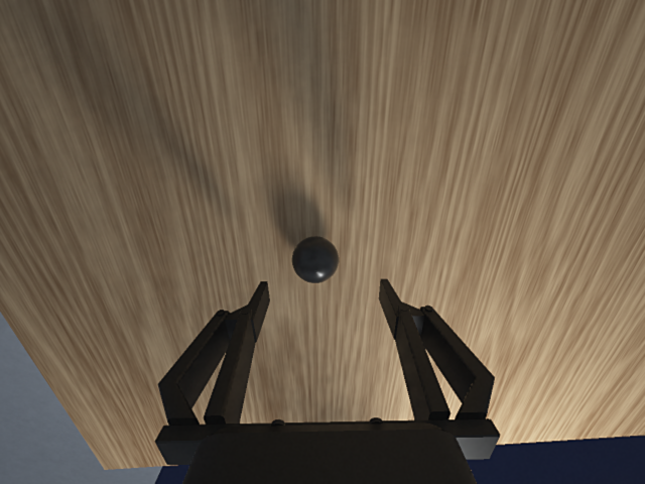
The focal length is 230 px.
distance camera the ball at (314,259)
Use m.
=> 0.177 meters
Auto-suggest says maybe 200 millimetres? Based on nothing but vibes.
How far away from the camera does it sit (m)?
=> 0.177 meters
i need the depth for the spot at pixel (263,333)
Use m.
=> 0.25 meters
